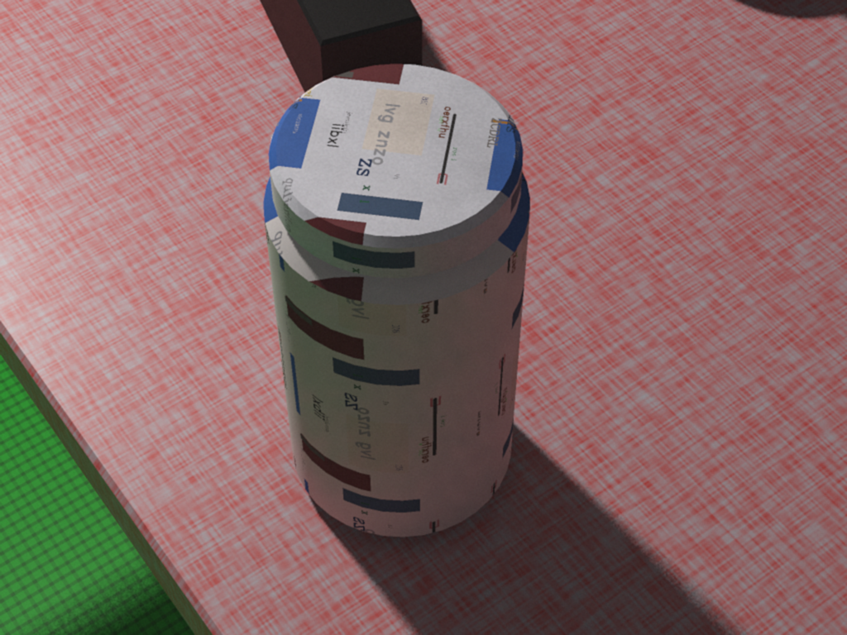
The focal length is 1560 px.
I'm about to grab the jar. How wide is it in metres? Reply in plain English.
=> Approximately 0.067 m.
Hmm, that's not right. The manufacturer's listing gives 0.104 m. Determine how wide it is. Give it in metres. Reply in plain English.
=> 0.104 m
